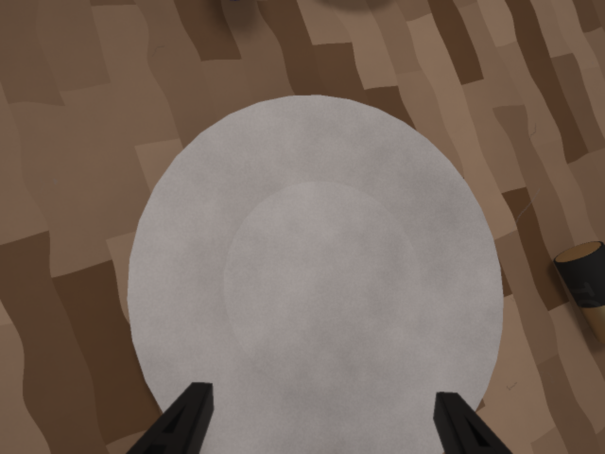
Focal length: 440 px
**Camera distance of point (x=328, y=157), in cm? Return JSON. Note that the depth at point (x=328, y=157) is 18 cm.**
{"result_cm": 18}

